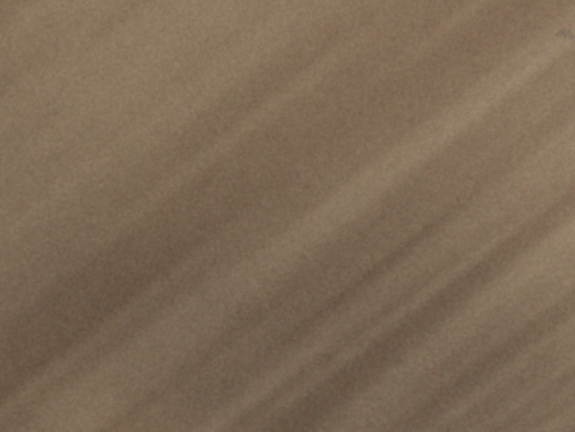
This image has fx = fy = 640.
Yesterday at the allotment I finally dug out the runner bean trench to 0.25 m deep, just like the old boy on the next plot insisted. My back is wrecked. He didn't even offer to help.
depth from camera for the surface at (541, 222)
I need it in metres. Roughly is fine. 0.09 m
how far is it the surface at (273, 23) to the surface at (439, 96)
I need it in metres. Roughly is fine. 0.02 m
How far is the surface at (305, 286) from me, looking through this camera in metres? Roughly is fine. 0.09 m
